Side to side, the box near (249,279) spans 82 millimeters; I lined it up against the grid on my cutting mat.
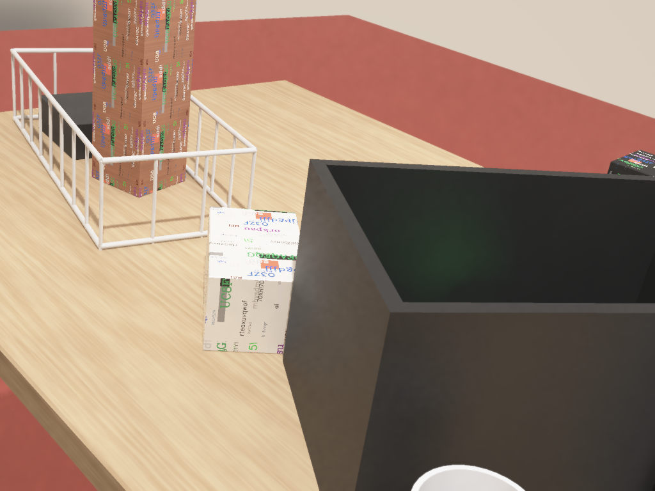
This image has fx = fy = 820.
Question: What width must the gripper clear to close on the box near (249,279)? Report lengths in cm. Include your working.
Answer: True span = 8.2 cm (from the question)
There's nothing to calculate: the width is 8.2 cm.
